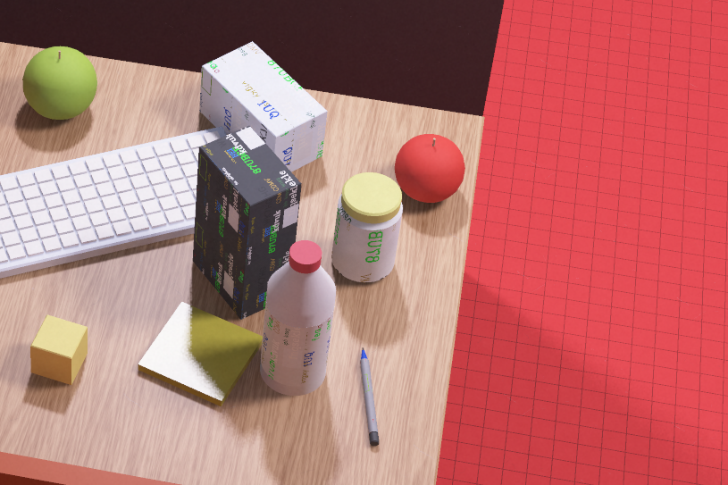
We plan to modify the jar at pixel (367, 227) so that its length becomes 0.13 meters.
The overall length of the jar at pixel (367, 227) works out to 0.12 meters.
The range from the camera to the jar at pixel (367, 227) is 2.17 meters.
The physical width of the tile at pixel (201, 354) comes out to 0.09 meters.
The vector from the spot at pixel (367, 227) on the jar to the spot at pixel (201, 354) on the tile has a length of 0.21 meters.
